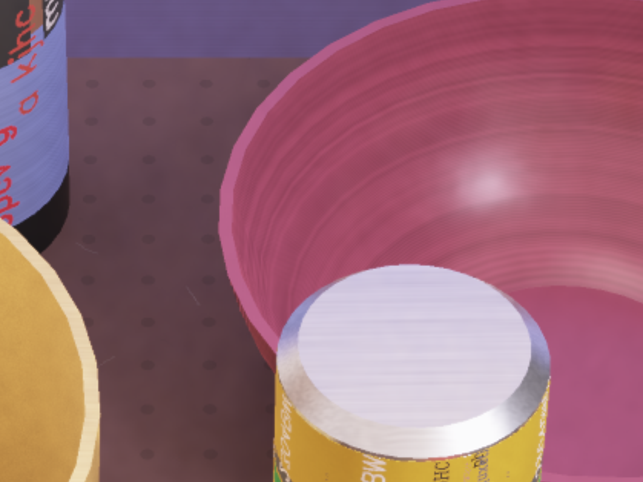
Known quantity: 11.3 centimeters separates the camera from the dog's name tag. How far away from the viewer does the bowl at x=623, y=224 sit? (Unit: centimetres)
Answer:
93.4
